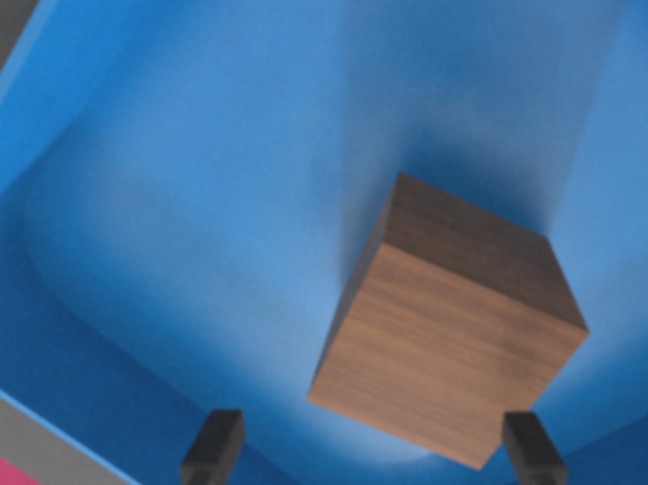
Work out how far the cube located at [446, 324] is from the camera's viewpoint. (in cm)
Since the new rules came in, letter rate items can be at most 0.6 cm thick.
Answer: 10.4 cm.
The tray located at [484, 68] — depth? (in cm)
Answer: 12.5 cm.
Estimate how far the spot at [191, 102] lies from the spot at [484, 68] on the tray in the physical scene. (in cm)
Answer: 7.8 cm.
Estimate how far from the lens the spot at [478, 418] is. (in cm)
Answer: 11.3 cm.
